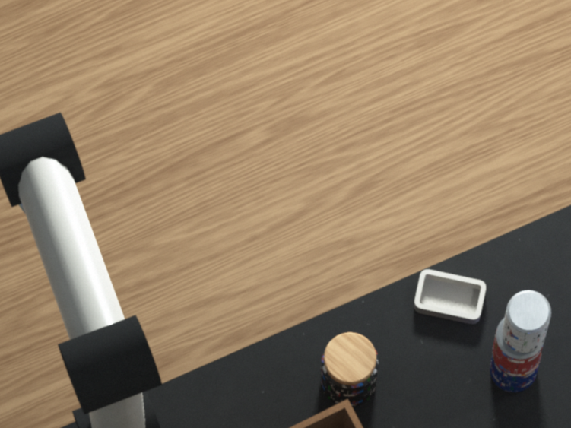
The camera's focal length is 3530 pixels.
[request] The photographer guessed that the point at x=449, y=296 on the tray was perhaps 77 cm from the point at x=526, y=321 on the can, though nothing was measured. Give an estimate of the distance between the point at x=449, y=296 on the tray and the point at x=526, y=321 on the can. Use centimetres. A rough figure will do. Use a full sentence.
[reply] Measured point to point, the point at x=449, y=296 on the tray and the point at x=526, y=321 on the can are 38 cm apart.
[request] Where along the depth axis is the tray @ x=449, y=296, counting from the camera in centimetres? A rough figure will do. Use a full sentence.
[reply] Seen from the camera, the tray @ x=449, y=296 lies at a depth of 560 cm.
